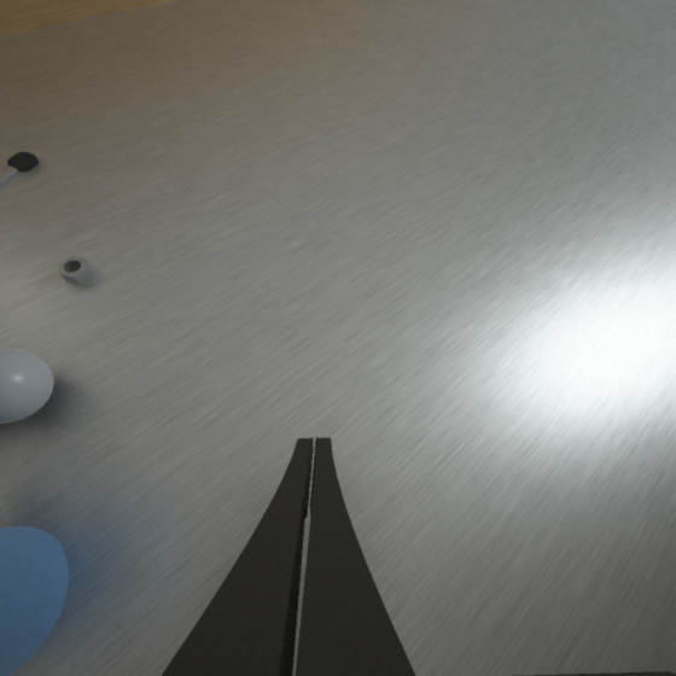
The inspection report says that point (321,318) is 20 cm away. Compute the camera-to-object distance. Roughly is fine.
20 cm
